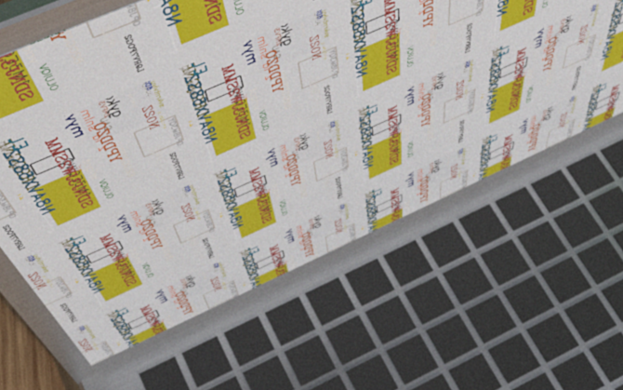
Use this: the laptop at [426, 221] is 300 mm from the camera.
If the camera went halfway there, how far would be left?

150 mm

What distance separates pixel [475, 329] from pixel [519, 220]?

around 40 mm

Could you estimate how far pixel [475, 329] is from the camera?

around 284 mm

